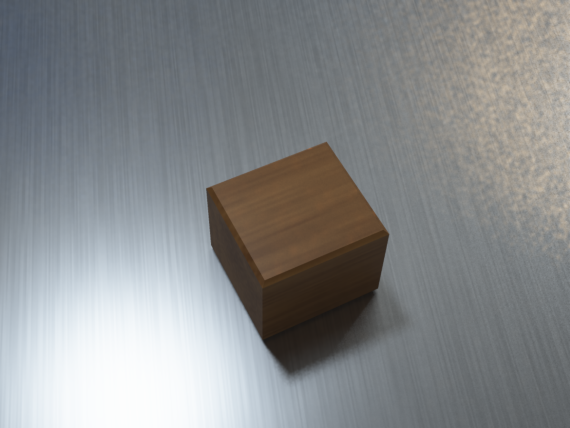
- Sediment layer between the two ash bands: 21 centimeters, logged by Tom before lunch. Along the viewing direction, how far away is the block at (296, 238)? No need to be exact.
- That's 26 centimeters.
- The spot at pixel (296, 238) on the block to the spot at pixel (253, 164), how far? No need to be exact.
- 6 centimeters
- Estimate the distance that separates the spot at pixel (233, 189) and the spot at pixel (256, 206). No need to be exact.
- That's roughly 1 centimeter.
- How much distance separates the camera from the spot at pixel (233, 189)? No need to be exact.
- Maybe 27 centimeters.
